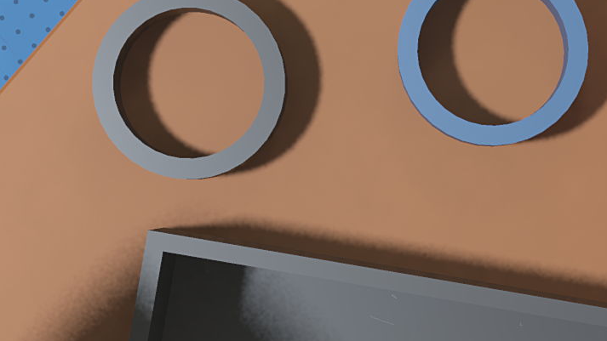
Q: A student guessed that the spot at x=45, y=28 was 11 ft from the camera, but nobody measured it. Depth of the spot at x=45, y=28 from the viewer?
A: 8.6 ft
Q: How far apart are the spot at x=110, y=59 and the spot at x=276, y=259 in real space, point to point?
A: 0.5 ft
